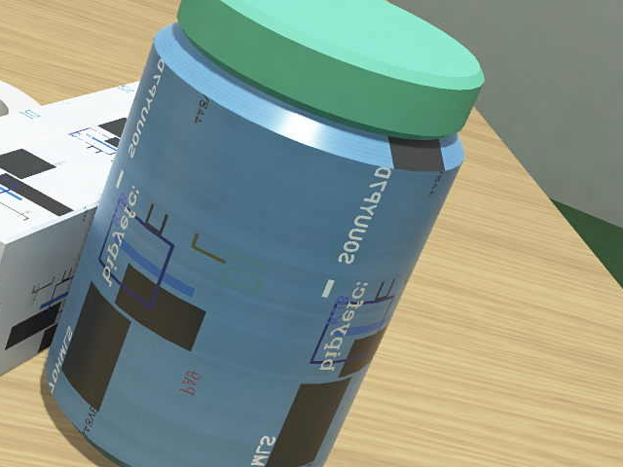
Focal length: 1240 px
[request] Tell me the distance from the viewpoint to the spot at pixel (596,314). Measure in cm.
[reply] 49.8
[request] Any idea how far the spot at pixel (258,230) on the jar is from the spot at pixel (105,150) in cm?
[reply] 9.8
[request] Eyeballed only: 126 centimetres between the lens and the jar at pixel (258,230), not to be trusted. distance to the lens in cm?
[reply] 25.8
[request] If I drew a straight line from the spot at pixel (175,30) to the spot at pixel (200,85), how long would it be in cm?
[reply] 2.5
